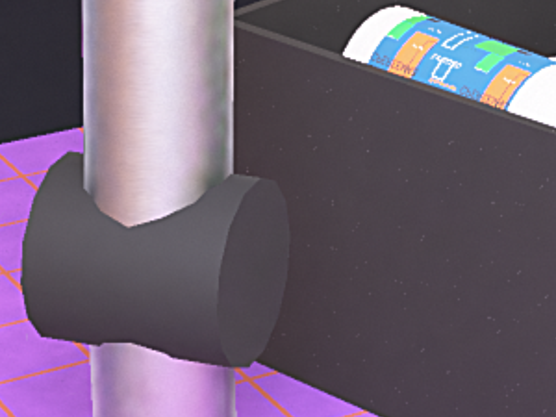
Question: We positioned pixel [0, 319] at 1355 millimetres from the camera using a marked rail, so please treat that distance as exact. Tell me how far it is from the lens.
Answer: 1355 millimetres.

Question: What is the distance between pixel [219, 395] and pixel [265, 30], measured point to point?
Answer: 221 millimetres.

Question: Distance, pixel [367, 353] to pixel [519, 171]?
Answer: 146 millimetres.

